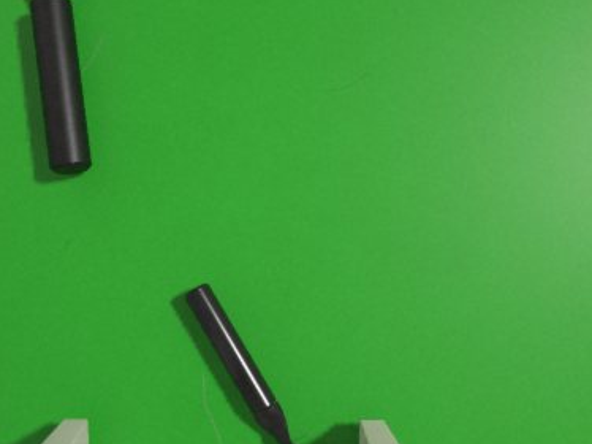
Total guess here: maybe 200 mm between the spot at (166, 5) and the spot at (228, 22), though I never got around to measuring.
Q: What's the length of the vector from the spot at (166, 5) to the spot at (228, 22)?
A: 17 mm
